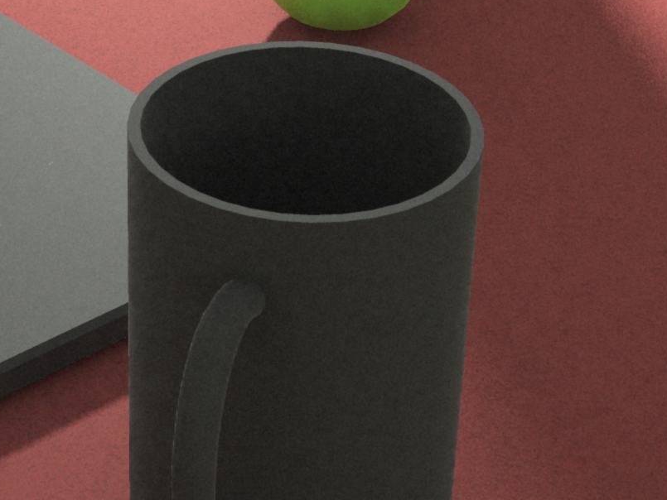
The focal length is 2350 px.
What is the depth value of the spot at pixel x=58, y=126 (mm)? about 744 mm
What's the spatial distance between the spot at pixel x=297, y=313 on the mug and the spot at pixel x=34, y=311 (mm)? about 150 mm
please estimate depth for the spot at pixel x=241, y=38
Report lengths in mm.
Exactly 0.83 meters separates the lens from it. 830 mm
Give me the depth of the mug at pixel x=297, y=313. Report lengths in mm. about 532 mm
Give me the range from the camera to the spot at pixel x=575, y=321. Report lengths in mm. about 693 mm
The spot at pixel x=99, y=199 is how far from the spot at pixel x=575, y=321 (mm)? about 148 mm
